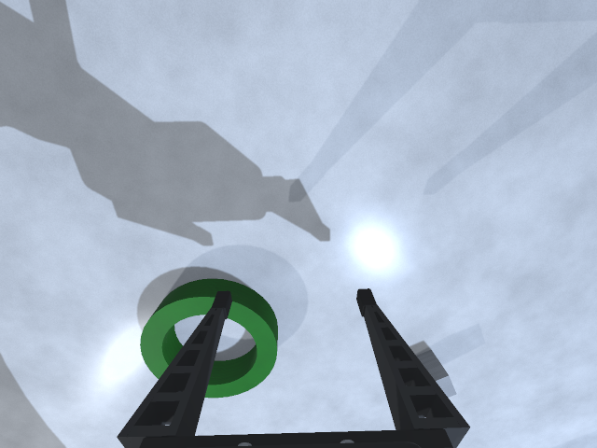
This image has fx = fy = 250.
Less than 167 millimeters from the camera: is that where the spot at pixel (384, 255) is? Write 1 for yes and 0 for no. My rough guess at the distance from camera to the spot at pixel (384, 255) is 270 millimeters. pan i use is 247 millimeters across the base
0
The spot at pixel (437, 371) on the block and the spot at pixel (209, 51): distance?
roughly 311 millimeters
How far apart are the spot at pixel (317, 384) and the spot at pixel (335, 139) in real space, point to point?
roughly 240 millimeters
